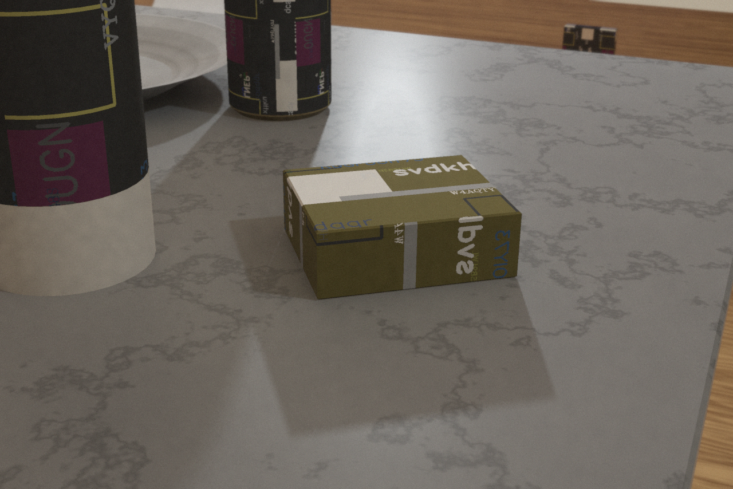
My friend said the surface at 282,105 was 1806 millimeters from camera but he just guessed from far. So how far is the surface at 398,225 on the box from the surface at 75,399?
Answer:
143 millimeters
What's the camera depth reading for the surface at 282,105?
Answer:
627 millimeters
